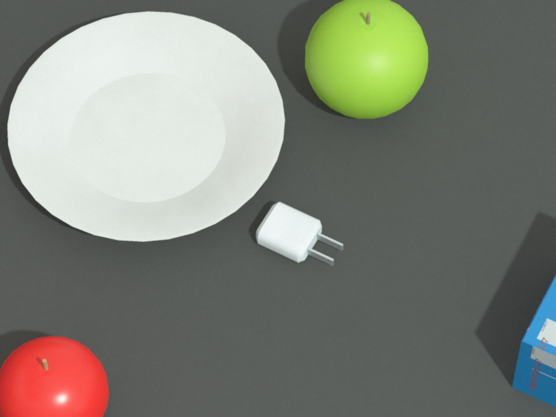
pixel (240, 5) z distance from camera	1.384 metres
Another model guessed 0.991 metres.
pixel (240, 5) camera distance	1.384 metres
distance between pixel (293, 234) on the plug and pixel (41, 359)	0.192 metres
